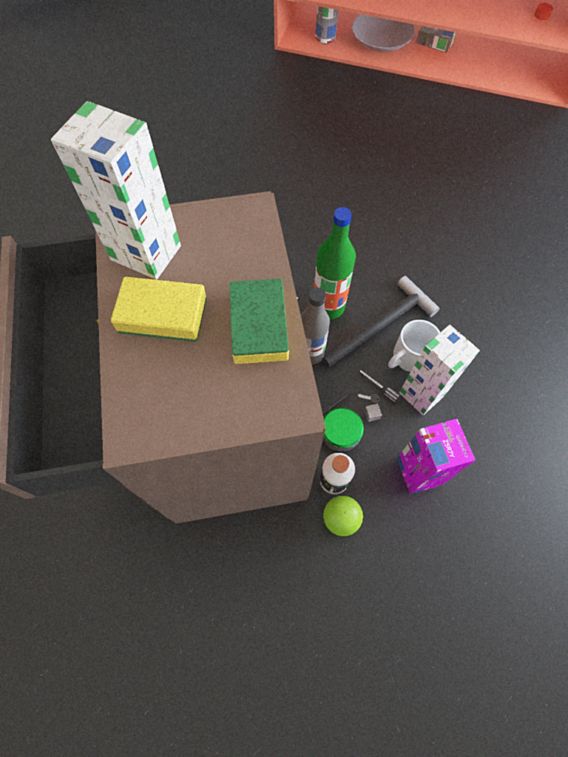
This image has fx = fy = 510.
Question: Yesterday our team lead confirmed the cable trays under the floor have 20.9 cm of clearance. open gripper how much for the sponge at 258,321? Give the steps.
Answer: Distance ~ 62.1 cm
Opposite edges: (231, 322), (285, 319)
Size in pixels = sqrt((285 - 231)**2 + (322 - 319)**2) = 54 px
Physical size = distance * size in pixels / focal length = 62.1 * 54 / 510 = 6.6 cm
